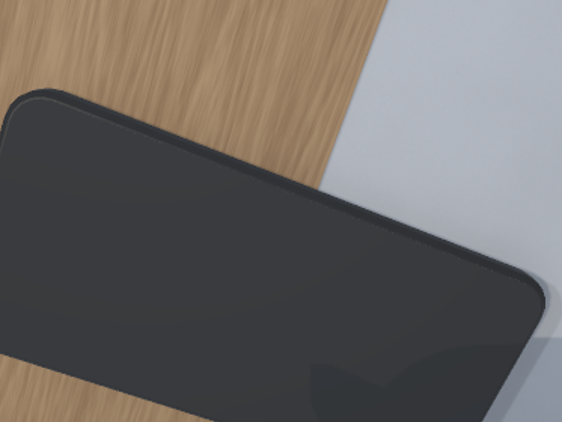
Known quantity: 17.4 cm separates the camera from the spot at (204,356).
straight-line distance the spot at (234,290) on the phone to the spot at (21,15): 8.6 cm.
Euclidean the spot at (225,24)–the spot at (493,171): 8.1 cm.
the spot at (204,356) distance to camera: 17.4 cm.
